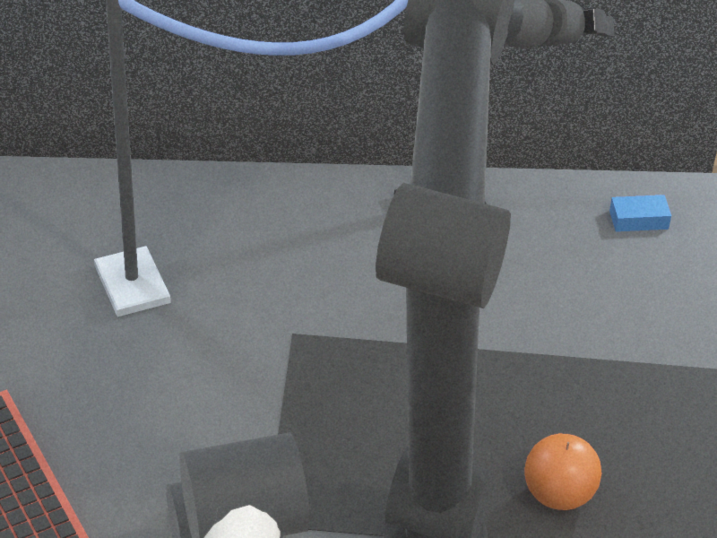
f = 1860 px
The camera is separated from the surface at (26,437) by 196 centimeters.
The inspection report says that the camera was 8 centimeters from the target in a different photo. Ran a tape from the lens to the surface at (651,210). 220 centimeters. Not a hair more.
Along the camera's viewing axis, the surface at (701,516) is 190 centimeters out.
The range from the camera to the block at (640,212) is 220 centimeters.
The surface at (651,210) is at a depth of 220 centimeters.
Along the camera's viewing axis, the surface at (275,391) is 200 centimeters out.
